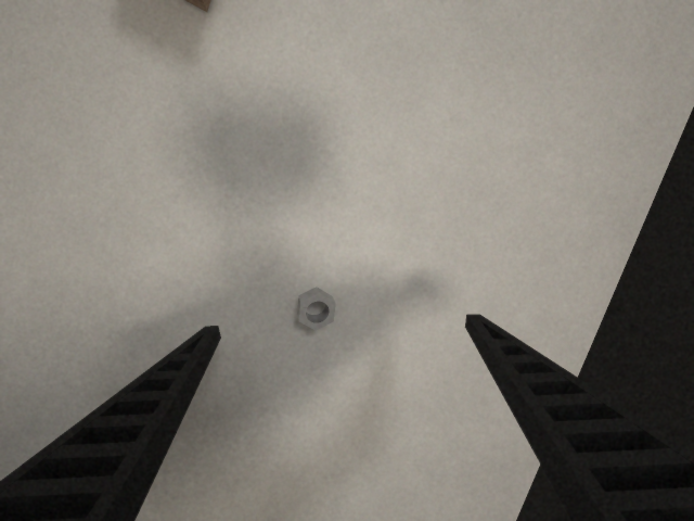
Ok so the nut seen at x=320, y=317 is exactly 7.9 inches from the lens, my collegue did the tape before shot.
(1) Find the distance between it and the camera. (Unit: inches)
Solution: 7.9 inches.
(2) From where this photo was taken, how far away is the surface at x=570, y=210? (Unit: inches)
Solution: 9.1 inches.
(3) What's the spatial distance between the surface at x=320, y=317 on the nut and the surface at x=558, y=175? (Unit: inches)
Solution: 7.3 inches.
